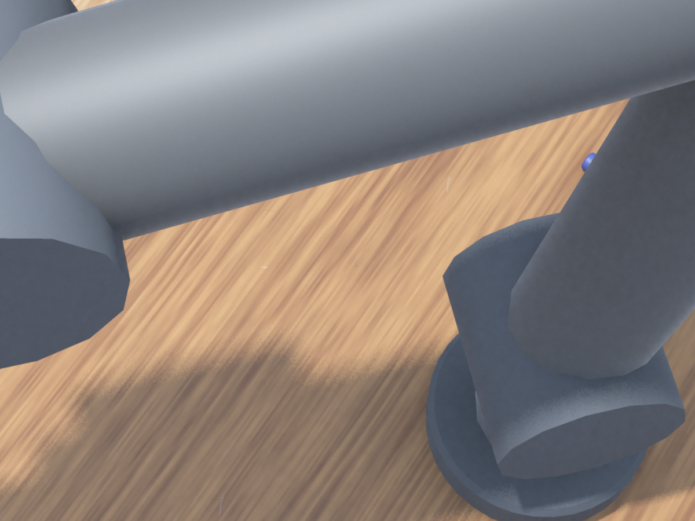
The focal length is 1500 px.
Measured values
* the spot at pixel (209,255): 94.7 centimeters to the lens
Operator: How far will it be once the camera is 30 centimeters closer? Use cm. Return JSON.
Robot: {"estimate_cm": 64.7}
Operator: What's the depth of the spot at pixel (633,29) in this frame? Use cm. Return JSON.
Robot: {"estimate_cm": 45.5}
